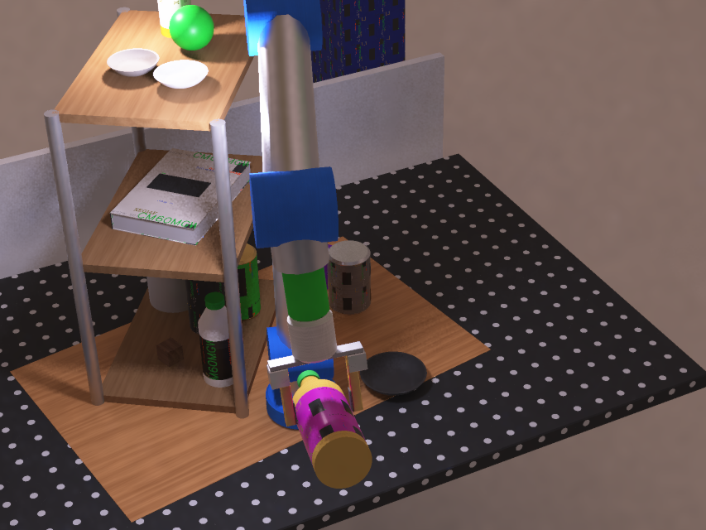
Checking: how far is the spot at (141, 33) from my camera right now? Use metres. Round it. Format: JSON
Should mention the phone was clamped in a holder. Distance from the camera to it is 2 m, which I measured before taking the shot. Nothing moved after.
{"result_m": 2}
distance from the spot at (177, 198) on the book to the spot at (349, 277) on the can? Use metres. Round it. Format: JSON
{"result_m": 0.3}
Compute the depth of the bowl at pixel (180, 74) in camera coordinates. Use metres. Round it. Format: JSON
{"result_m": 1.9}
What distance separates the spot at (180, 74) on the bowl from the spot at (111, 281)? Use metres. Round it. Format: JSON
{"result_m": 0.6}
